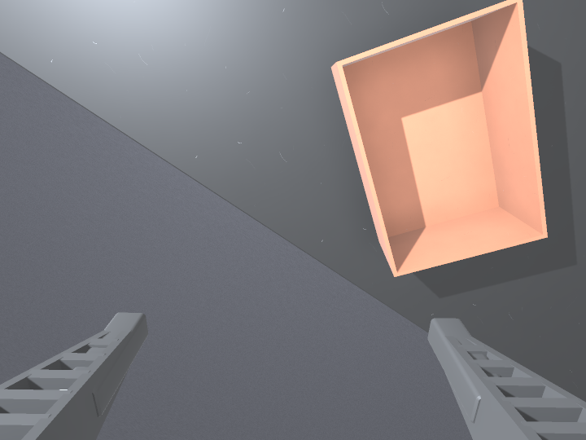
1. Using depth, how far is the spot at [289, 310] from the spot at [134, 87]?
47.3 inches.
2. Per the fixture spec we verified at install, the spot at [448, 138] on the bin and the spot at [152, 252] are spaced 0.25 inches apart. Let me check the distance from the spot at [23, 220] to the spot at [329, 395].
57.3 inches.
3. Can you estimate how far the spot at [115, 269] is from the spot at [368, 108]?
53.4 inches.
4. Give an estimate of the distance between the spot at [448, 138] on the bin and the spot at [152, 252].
About 49.7 inches, going by the photo. Is 0.25 inches a typo?
